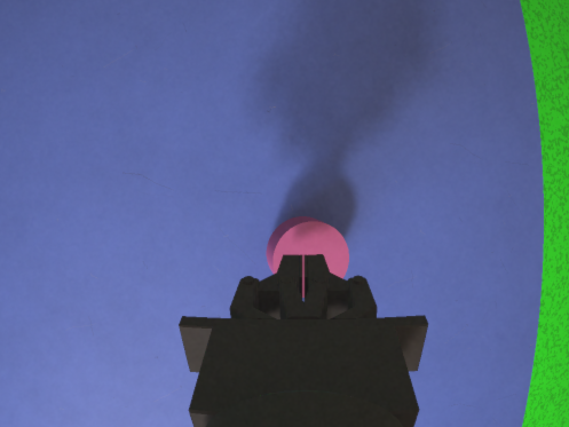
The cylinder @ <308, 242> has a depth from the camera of 20 cm.
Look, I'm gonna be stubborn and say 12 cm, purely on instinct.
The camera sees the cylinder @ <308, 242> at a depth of 20 cm.
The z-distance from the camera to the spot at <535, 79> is 25 cm.
